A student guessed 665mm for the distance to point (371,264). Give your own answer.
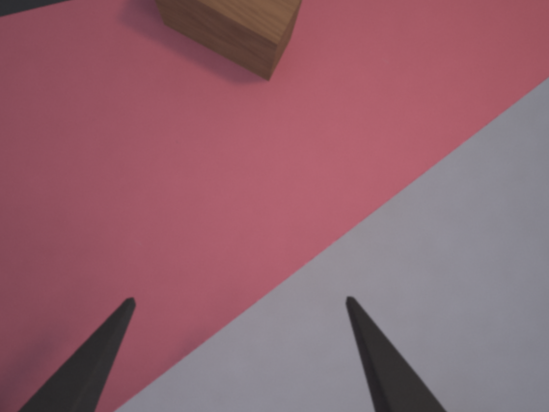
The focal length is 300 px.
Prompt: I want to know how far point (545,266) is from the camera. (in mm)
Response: 1256mm

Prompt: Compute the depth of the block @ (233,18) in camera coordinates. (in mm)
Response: 240mm

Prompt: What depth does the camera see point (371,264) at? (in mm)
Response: 1169mm

